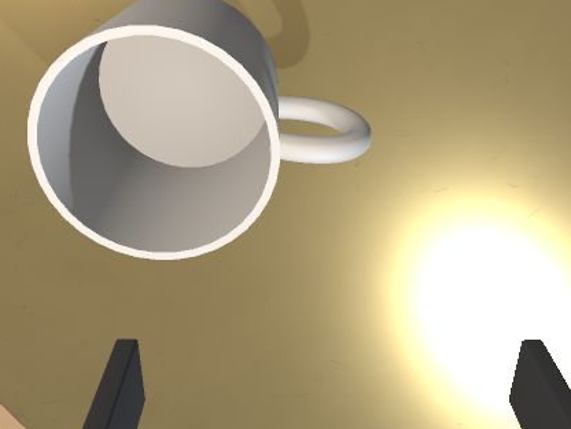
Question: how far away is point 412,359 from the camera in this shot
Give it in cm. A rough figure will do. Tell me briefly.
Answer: It's roughly 35 cm from the lens.

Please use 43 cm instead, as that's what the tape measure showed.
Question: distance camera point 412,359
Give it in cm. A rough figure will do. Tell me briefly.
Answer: Depth: 43 cm.

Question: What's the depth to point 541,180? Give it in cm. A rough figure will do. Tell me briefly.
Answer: The depth is 37 cm.

